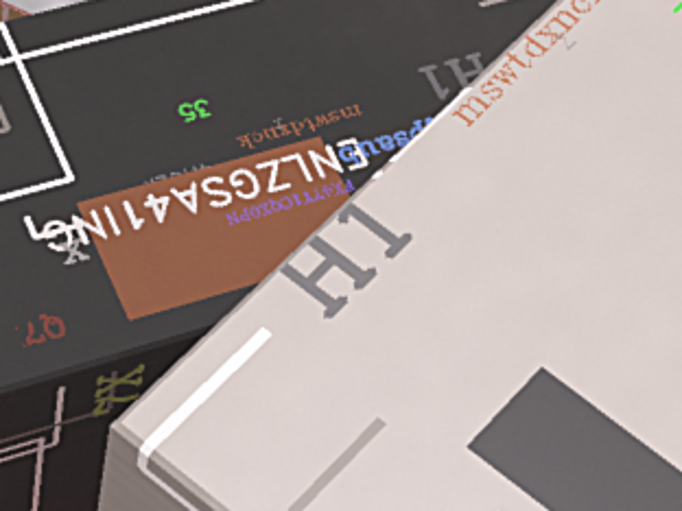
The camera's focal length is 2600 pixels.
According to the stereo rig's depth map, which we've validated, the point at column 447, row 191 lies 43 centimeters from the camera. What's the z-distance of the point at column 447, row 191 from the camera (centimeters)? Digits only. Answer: 43
